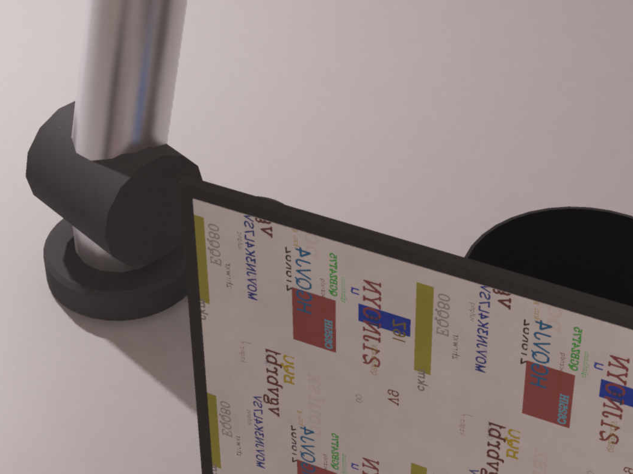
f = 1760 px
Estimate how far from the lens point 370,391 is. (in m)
It's about 1.03 m away.
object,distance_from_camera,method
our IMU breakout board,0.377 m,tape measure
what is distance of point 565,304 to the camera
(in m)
About 0.922 m.
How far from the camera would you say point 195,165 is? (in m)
I'd say 1.521 m.
